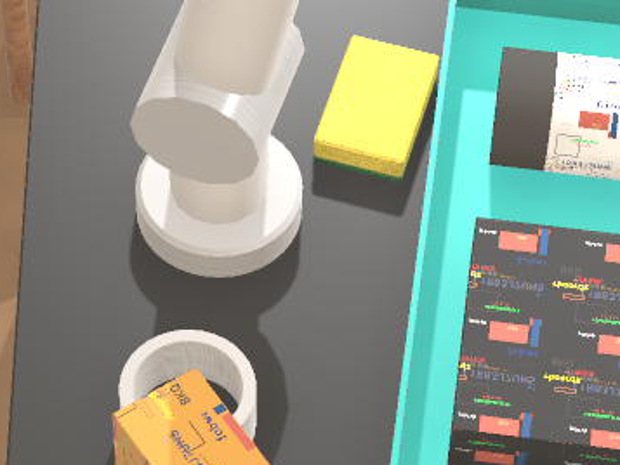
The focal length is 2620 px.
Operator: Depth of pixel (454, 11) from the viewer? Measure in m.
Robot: Approx. 1.95 m
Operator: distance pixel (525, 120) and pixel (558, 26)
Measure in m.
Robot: Approx. 0.17 m
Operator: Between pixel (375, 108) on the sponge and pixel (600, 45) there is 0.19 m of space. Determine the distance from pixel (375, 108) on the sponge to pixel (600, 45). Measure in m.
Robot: 0.19 m
